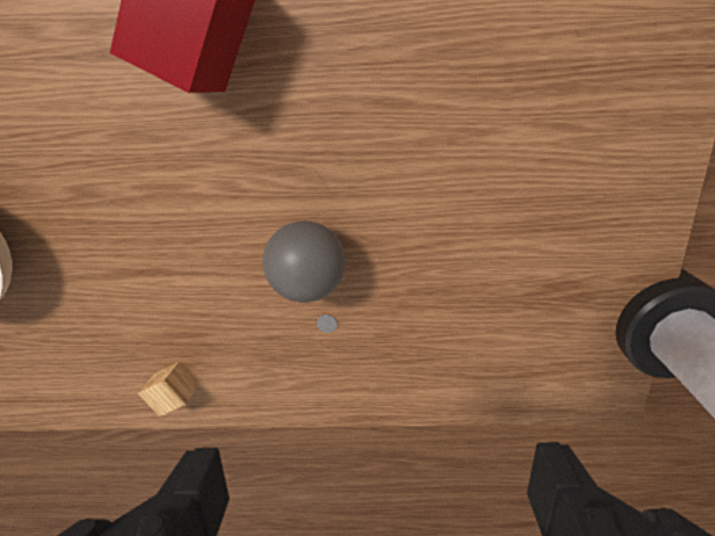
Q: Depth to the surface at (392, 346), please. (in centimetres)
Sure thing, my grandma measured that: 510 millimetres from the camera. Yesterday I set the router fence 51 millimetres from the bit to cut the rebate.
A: 51 cm
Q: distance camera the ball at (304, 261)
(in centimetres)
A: about 38.9 cm
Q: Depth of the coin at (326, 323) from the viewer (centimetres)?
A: about 50.1 cm
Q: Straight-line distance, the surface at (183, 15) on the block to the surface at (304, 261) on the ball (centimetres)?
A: about 20.8 cm
